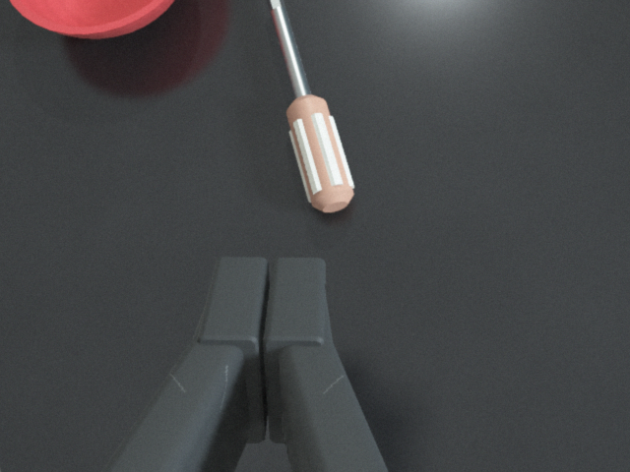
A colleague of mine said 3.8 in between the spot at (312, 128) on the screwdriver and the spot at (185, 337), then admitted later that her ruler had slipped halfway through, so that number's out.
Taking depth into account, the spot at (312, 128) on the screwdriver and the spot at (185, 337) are 3.4 in apart.
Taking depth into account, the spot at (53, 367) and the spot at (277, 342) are 6.1 in apart.
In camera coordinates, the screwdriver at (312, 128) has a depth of 8.7 in.
